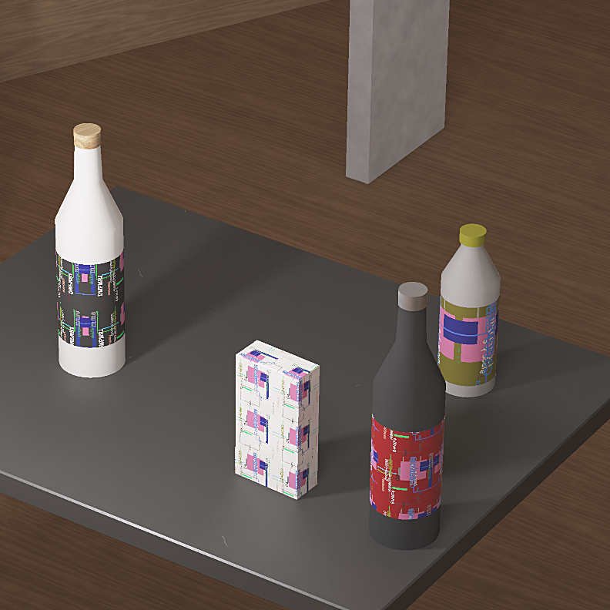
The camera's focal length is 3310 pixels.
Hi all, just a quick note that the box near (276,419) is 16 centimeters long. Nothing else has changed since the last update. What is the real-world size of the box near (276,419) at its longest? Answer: 16 centimeters, going by the figure you gave.
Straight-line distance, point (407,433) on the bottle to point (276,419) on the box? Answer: I get 18 centimeters.
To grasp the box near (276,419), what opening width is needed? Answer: 9 centimeters
